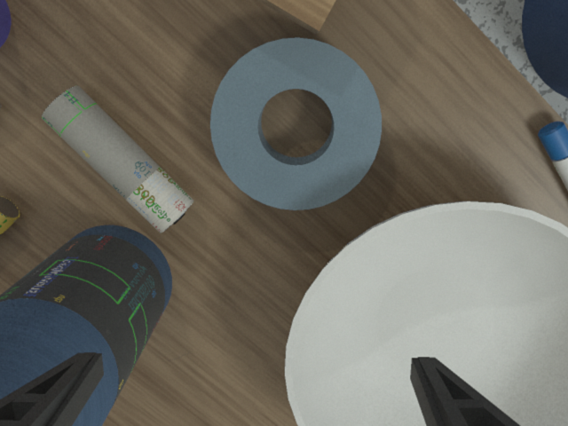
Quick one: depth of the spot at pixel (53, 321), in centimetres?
About 17.4cm

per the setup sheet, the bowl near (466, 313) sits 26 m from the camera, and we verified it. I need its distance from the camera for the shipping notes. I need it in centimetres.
It looks closer to 26.4cm, so I'd double-check that 26 m.

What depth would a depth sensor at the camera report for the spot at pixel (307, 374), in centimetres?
About 24.7cm

